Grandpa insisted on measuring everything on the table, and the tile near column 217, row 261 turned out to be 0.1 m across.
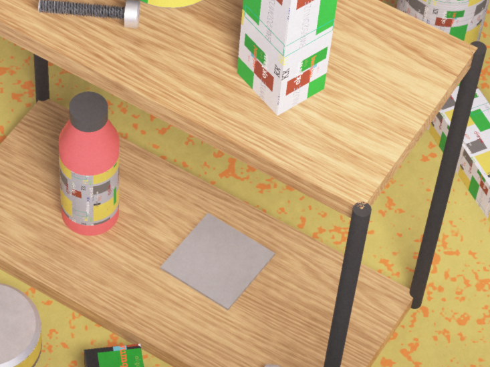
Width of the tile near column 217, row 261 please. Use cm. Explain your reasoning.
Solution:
True span ≈ 10.0 cm (as stated)
Answer: 10.0 cm
